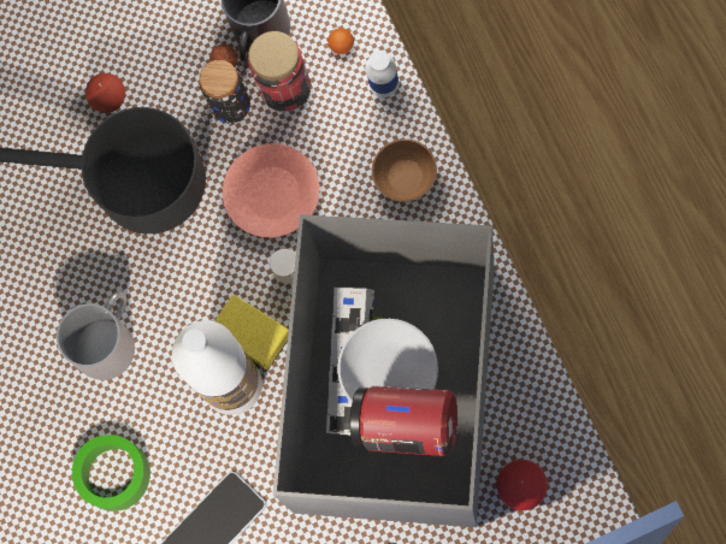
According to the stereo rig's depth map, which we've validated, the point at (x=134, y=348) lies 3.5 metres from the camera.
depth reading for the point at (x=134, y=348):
3.5 metres.
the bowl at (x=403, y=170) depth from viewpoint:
3.55 metres.
